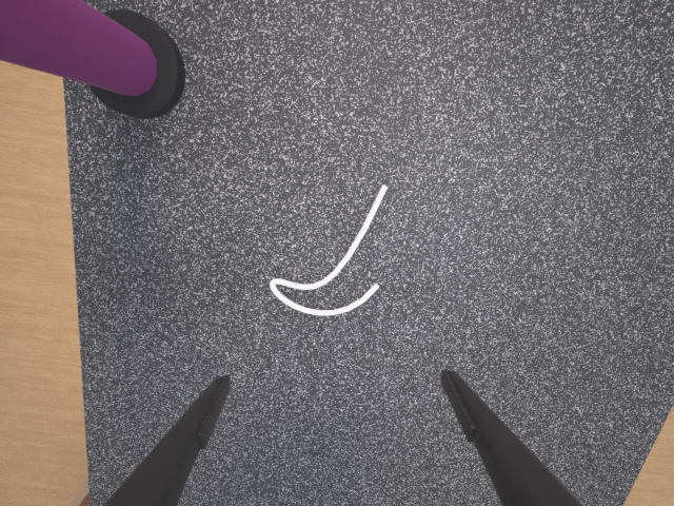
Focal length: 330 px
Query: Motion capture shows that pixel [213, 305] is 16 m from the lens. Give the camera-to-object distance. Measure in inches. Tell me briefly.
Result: About 15.5 in, going by the photo. Is 16 m a typo?
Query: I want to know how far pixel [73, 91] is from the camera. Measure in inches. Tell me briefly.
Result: About 13 in.
